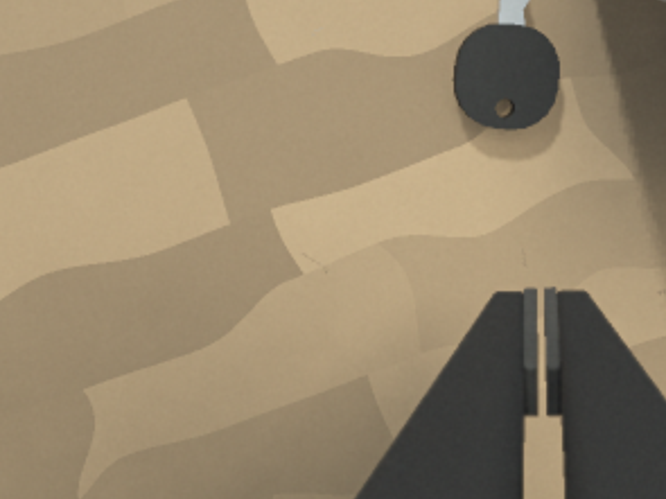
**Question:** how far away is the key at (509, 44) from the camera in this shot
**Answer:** 20.6 cm, roughly.

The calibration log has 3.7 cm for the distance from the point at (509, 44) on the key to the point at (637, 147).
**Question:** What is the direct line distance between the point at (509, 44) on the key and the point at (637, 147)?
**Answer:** Using the given value, 3.7 cm.

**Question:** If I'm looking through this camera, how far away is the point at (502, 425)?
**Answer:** Depth: 11.2 cm.

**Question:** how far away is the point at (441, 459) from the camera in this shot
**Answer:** The camera is 10.6 cm from the point at (441, 459).

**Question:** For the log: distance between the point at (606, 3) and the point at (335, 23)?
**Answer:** 5.6 cm

